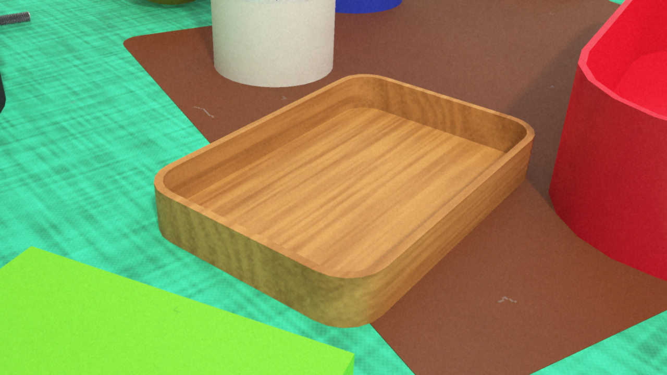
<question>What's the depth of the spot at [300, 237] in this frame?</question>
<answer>Roughly 22.9 cm from the viewpoint.</answer>
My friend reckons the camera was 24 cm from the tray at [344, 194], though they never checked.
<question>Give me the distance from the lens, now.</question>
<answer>Close to 25.2 cm.</answer>
